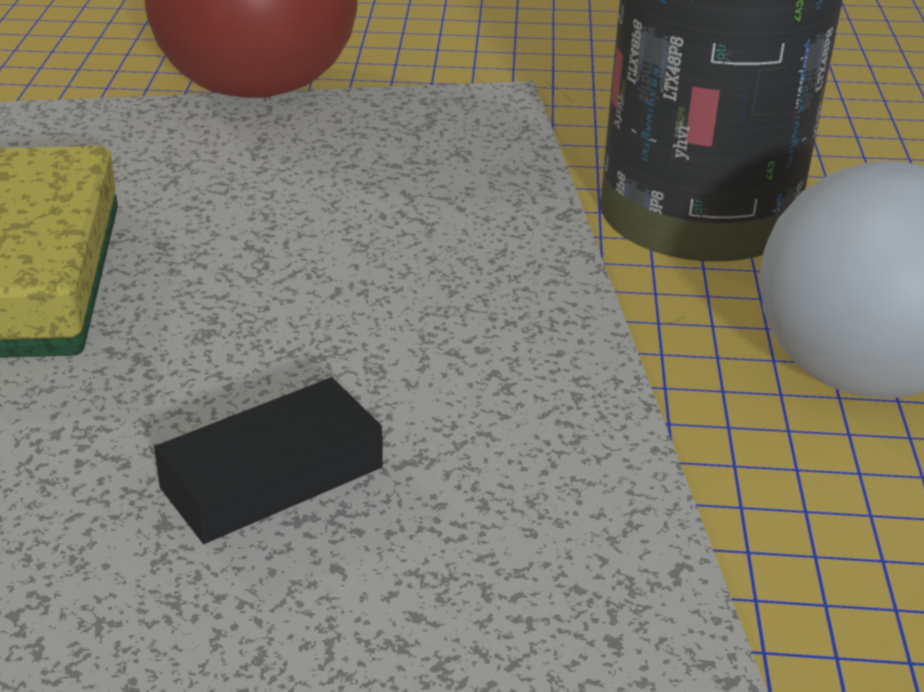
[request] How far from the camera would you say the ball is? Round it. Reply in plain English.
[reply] It's roughly 36 cm from the lens.
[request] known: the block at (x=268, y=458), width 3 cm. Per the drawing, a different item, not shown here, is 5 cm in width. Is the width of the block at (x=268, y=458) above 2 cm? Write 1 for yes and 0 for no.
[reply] 1
